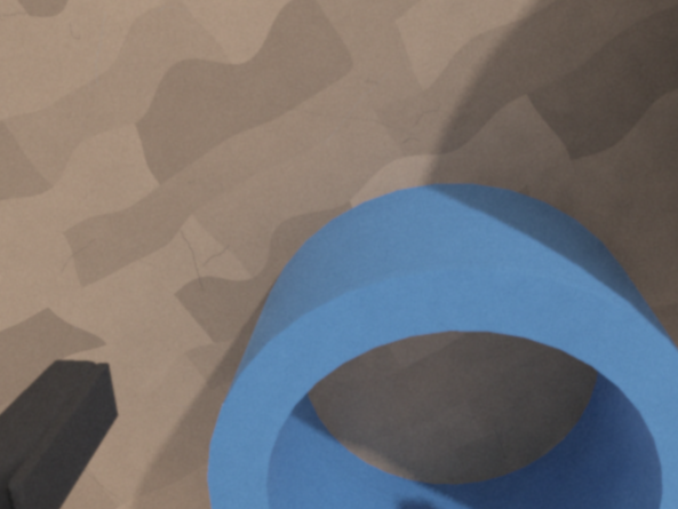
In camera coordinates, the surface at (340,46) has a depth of 14.9 centimetres.
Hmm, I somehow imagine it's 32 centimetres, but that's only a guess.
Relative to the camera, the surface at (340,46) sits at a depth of 14.9 centimetres.
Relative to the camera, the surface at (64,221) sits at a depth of 17.2 centimetres.
